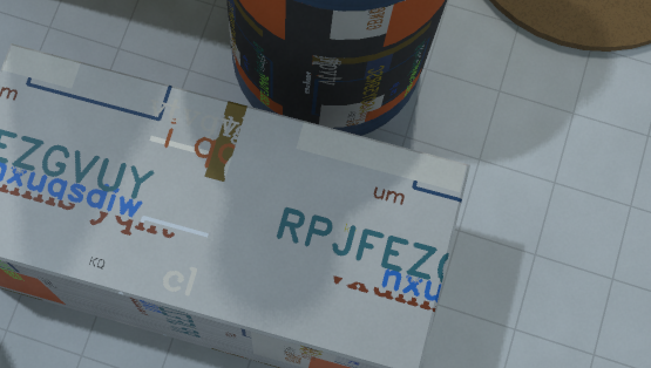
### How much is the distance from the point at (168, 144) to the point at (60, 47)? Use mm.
104 mm

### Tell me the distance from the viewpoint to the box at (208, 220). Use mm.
297 mm

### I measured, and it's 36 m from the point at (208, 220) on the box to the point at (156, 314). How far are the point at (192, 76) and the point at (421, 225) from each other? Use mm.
123 mm

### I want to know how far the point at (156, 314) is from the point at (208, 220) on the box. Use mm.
36 m can't be right. It looks like about 36 mm.

